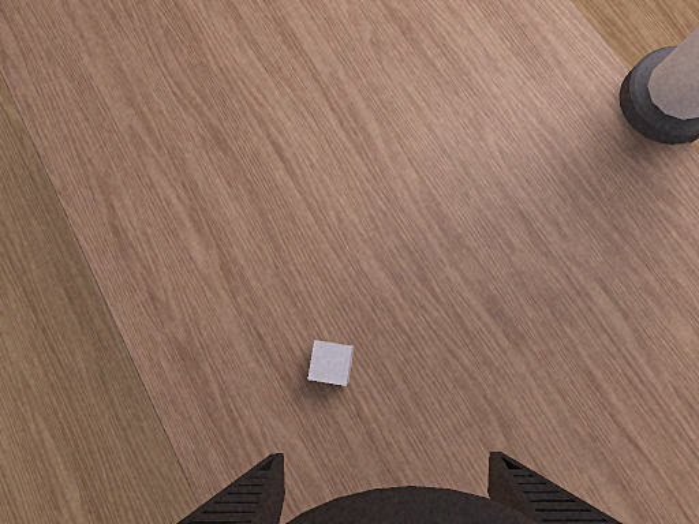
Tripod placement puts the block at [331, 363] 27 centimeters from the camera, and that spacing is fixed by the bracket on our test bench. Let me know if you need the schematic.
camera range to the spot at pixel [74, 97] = 35 centimeters
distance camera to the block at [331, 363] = 27 centimeters
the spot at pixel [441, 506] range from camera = 6 centimeters
